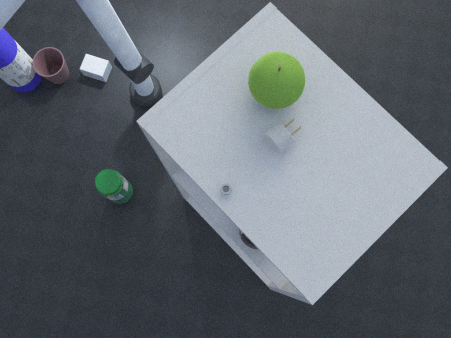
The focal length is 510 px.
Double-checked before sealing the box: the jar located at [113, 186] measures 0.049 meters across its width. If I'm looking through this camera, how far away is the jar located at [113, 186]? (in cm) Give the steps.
True size: about 4.9 cm, as given
Opposite edges: (104, 196), (122, 176)
Apparent size = sqrt((122 - 104)^2 + (196 - 176)^2) = 27 px
Distance = focal length * true size / apparent size = 510 * 4.9 / 27 = 92.6 cm
